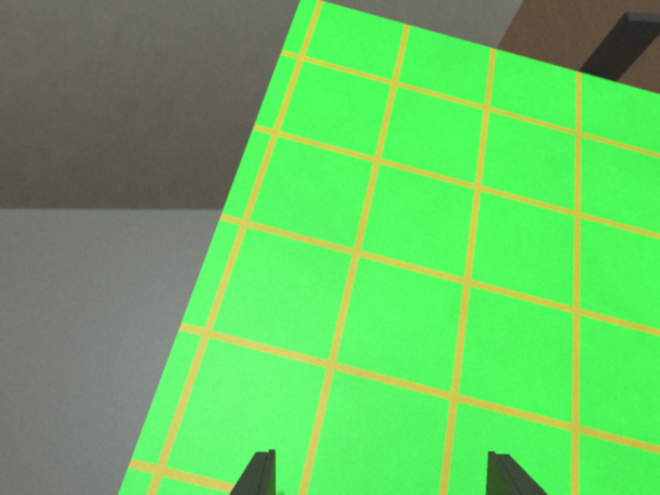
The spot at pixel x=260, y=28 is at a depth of 0.54 metres.
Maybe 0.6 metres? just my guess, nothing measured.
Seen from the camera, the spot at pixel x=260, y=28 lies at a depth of 0.54 metres.
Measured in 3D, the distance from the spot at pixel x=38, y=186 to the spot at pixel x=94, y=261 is 0.67 metres.
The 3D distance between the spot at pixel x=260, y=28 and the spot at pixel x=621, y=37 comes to 1.27 metres.
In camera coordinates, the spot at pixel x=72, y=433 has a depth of 0.2 metres.
